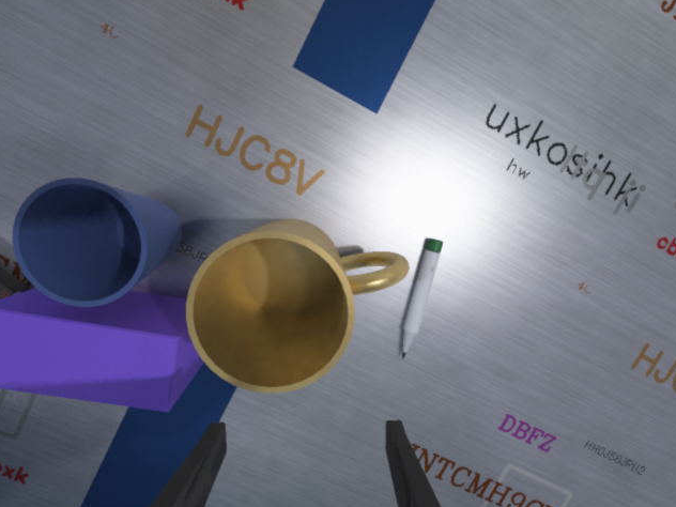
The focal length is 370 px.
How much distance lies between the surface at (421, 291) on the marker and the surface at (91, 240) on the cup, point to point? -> They're about 22.4 centimeters apart.
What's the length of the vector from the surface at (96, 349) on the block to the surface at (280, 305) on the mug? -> About 11.5 centimeters.
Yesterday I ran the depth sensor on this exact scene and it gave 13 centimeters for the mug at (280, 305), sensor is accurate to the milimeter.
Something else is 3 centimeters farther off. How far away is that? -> That comes to 16 centimeters.
